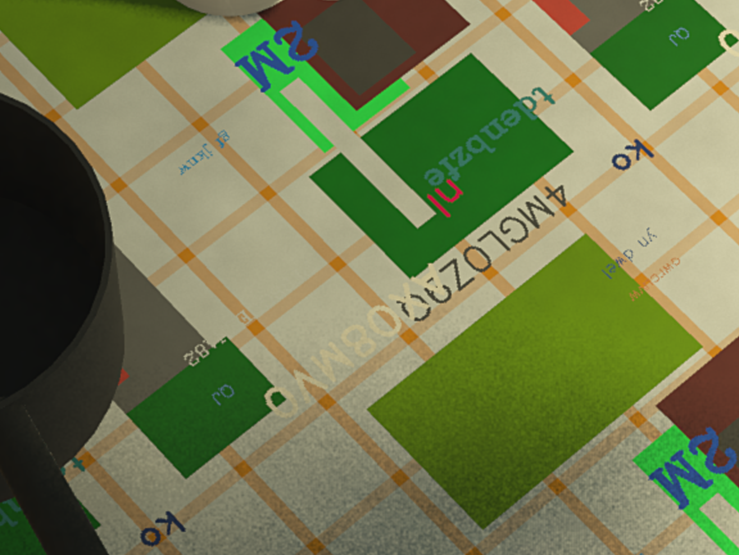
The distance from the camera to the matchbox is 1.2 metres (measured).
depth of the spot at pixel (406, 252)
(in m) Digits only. 1.4
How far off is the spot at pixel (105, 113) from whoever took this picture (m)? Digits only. 1.4
